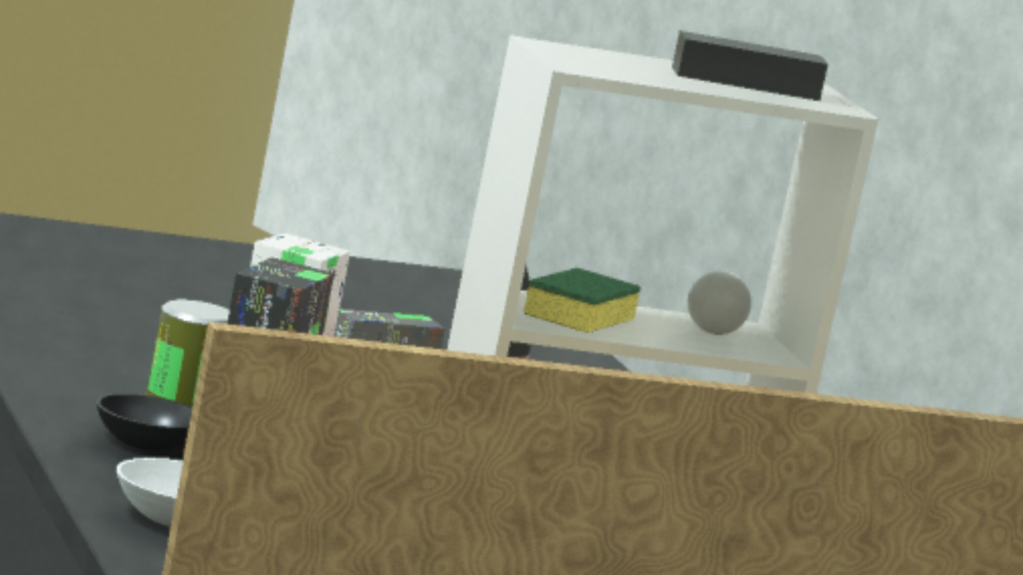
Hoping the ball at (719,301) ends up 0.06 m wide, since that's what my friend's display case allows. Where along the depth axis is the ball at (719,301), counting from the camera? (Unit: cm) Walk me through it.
Real size ≈ 5.5 cm
Endpoints: (689, 302), (751, 302)
Size in pixels = 751 − 689 = 62 px
Focal length ≈ 3950 px
Depth = focal length × real size / size in pixels = 3950 × 5.5 / 62 = 350.4 cm
